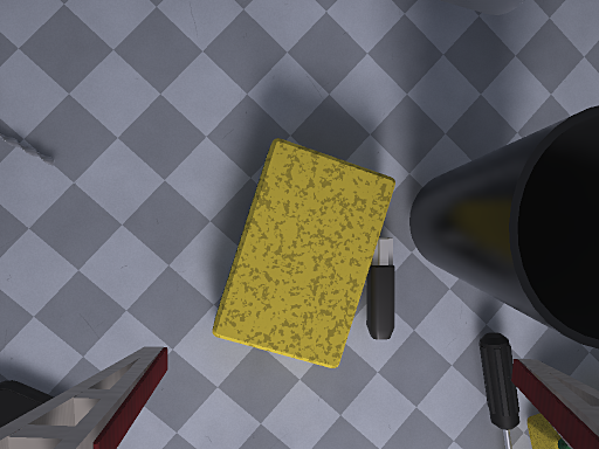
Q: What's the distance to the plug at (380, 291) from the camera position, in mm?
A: 232
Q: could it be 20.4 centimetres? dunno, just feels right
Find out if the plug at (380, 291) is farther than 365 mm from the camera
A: No
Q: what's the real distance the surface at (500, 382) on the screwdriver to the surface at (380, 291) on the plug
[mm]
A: 87
